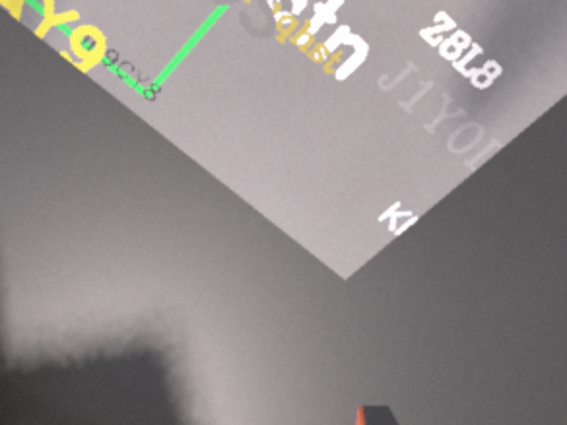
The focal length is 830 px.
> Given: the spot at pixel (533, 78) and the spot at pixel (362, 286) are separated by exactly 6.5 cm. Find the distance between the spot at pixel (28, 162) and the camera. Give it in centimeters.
18.4
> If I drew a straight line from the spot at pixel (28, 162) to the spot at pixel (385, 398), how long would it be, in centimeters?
10.7
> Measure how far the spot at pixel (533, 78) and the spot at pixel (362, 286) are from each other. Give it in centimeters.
6.5
